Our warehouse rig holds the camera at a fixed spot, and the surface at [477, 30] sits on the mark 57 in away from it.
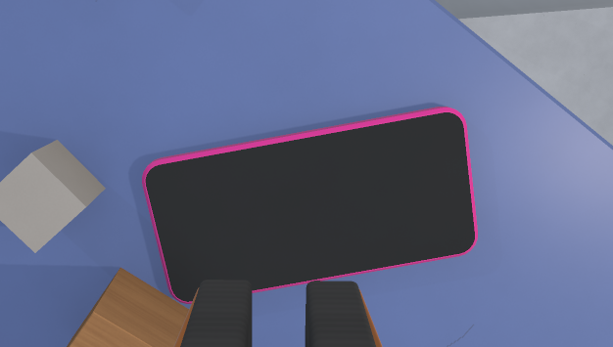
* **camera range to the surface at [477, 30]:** 57 in
